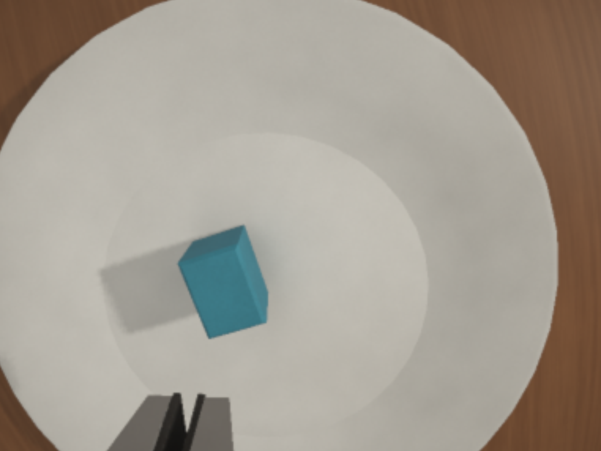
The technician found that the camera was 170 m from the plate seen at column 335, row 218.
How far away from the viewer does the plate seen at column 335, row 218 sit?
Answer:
It looks closer to 169 mm, so I'd double-check that 170 m.
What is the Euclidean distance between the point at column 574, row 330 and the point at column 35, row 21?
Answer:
Straight line: 279 mm.
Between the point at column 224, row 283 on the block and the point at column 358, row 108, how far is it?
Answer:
Around 76 mm, point to point.
